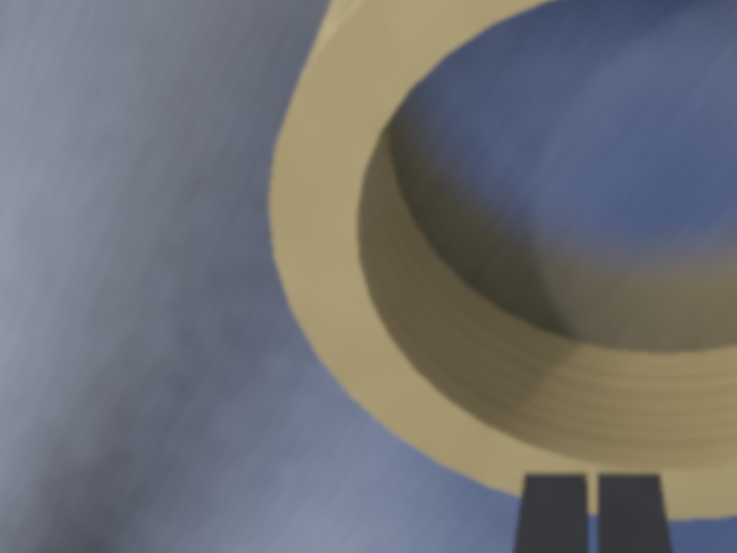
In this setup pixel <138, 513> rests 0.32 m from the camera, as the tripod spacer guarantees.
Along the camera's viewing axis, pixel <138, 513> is 0.32 m out.
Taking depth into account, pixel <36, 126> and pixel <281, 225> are 0.06 m apart.
